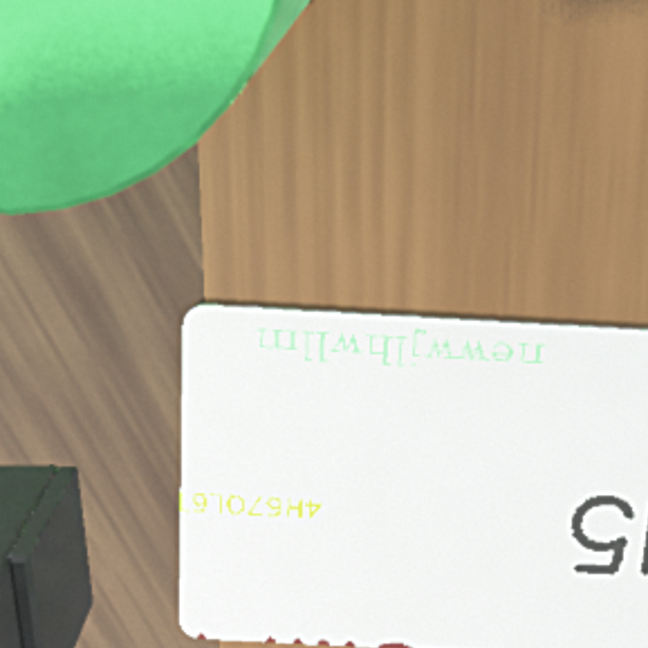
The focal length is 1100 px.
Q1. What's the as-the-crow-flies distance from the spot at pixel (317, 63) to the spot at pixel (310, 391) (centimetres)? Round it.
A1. 5 cm

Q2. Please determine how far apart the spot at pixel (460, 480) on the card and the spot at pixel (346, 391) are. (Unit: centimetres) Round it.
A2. 2 cm

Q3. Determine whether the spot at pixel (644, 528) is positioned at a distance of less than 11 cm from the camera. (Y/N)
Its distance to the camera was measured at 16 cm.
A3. N

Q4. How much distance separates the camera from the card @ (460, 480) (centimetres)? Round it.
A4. 16 cm

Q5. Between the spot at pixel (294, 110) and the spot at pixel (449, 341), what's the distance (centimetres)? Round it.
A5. 4 cm

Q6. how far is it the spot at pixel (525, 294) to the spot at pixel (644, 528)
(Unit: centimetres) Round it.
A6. 4 cm

